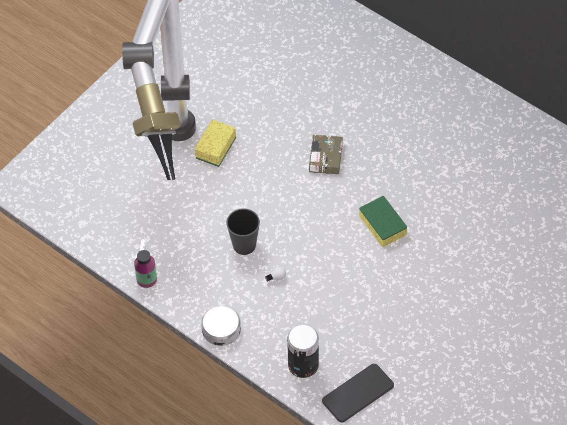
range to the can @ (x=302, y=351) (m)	3.98
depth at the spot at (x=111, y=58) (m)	5.5
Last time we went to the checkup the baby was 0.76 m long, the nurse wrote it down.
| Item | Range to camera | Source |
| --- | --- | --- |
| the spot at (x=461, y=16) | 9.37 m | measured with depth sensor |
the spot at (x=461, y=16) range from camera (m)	9.37
